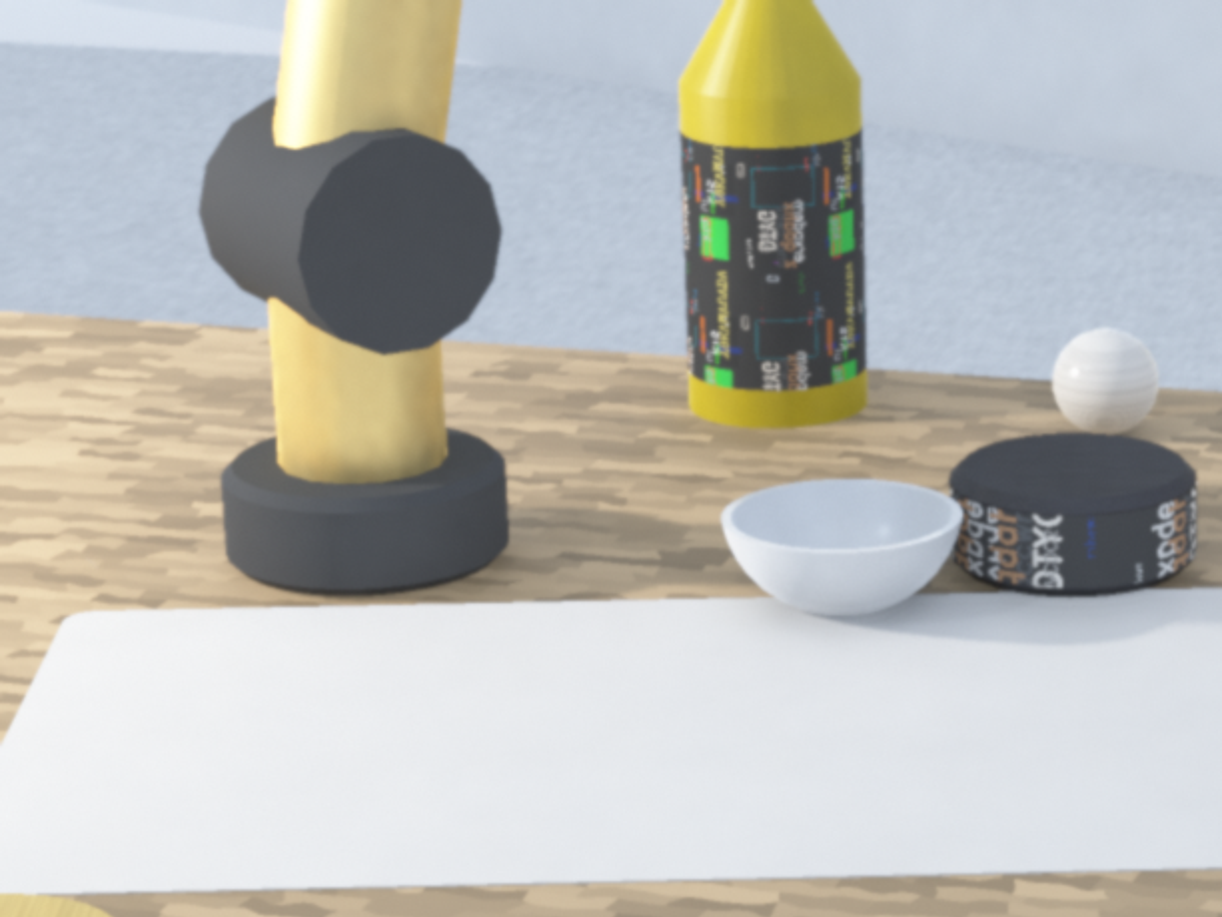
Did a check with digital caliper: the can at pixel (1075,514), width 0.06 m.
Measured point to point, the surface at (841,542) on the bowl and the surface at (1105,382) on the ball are 0.13 m apart.
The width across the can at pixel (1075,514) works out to 0.06 m.
